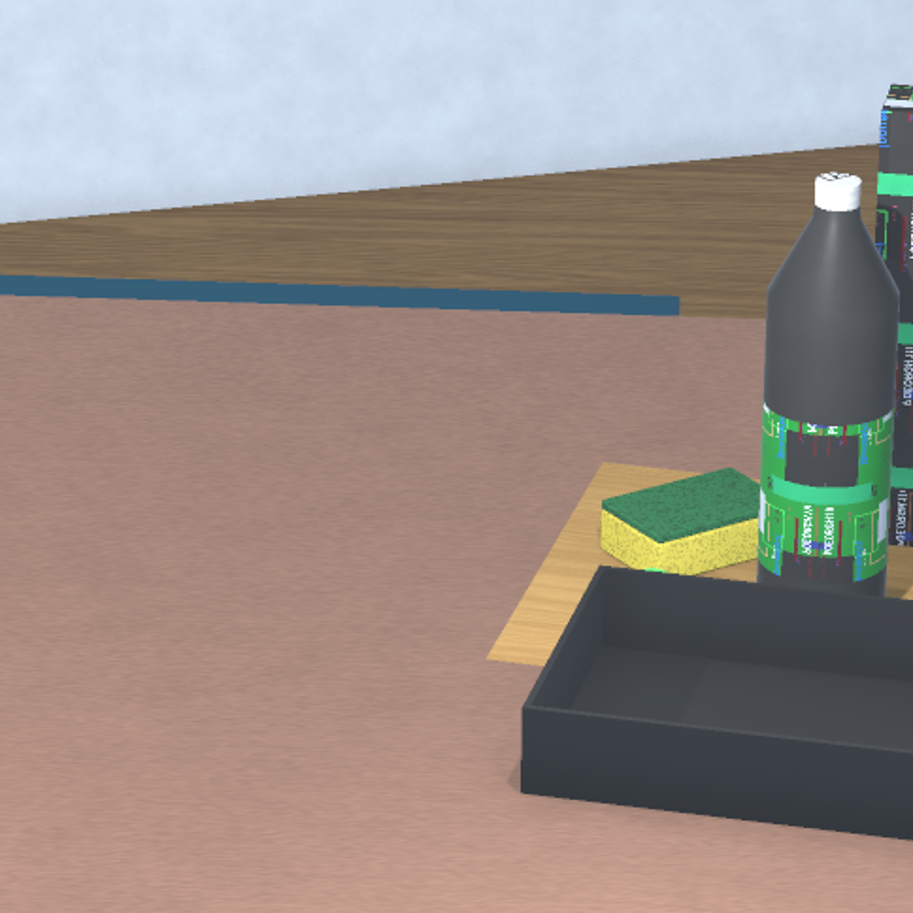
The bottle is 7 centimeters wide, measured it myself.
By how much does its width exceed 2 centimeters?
5 centimeters
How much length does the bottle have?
approx. 23 centimeters
